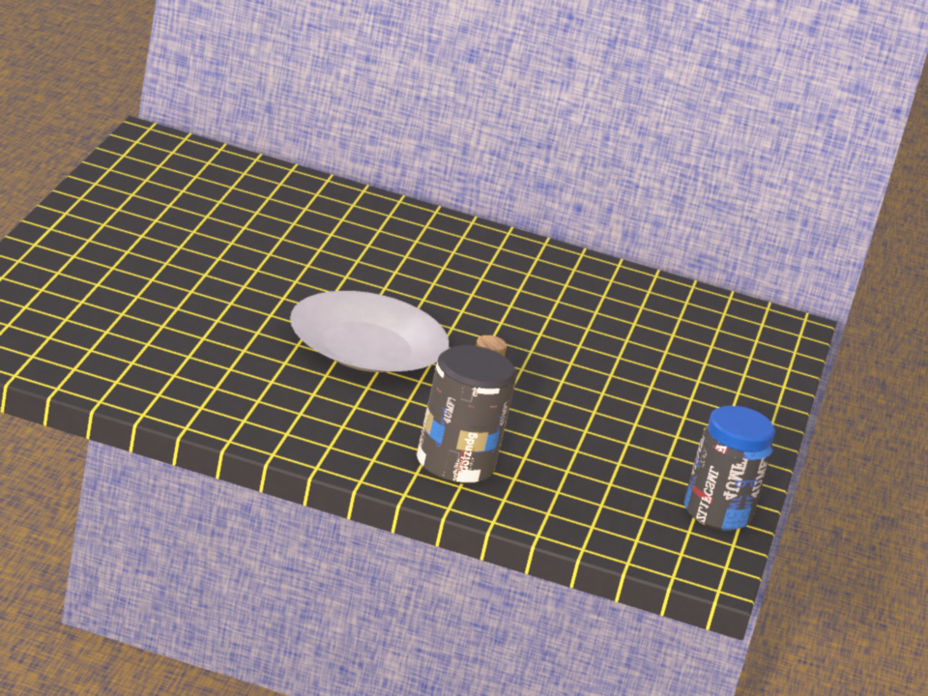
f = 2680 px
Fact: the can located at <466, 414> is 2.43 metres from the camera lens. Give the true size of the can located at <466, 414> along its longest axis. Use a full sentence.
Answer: Along its longest axis, the can located at <466, 414> measures 0.13 metres.
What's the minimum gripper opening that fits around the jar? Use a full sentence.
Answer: Edge to edge, the jar spans 0.06 metres.
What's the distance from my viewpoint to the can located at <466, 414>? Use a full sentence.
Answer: Seen from the camera, the can located at <466, 414> lies at a depth of 2.43 metres.
